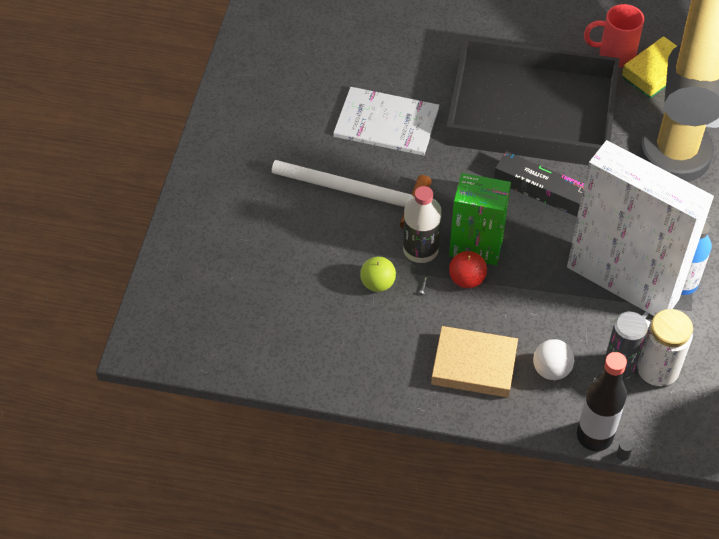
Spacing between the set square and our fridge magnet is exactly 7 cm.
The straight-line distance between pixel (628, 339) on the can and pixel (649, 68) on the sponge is 68 cm.
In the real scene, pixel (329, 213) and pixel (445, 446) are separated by 74 cm, point to point.
